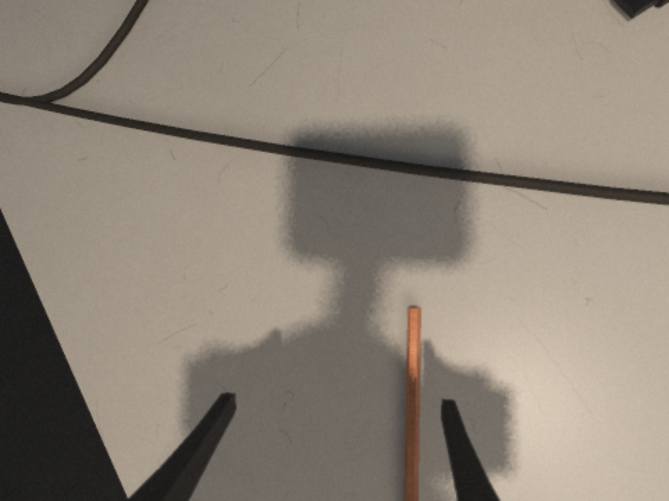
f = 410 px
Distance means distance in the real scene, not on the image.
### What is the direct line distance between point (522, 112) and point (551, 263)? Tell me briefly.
~6.3 centimetres

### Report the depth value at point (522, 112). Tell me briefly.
The camera is 15.9 centimetres from point (522, 112).

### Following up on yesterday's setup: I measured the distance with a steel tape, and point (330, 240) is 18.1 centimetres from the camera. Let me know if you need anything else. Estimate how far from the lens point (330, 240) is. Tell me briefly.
According to the information above, 18.1 centimetres.

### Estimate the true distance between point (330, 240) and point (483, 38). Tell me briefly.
11.4 centimetres

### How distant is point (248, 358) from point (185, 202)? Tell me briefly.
8.3 centimetres

